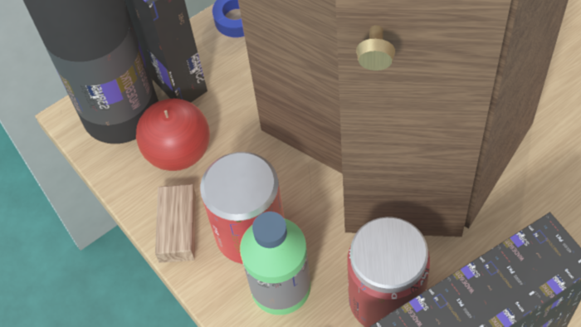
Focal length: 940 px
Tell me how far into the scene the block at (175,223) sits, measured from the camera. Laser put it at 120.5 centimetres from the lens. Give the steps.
Distance: about 120.5 cm, as given
So the depth is 120.5 cm.
